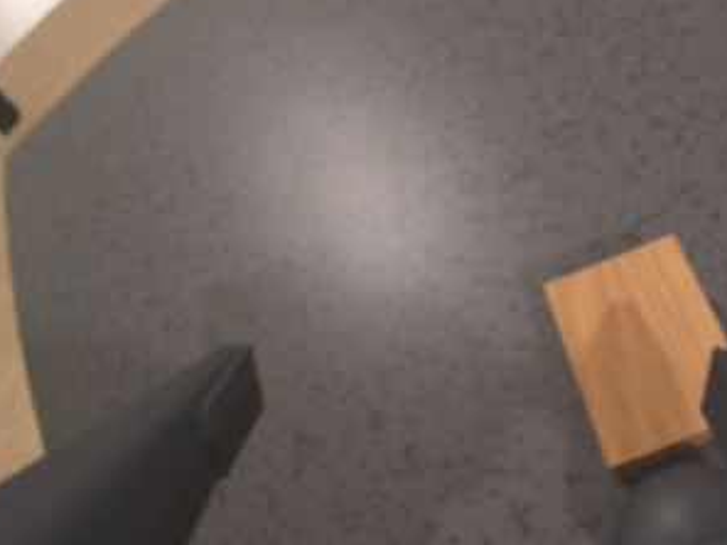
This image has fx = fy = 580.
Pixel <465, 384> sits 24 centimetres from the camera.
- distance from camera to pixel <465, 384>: 24 centimetres.
